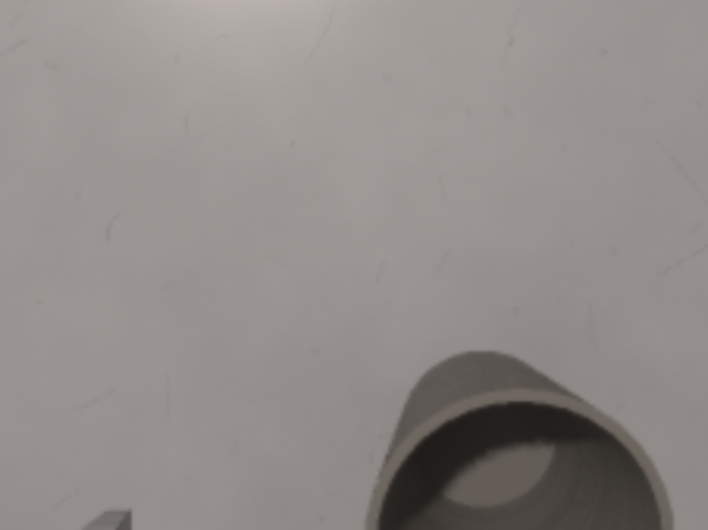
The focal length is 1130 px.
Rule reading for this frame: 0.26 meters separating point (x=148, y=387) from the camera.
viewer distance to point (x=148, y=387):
0.26 meters
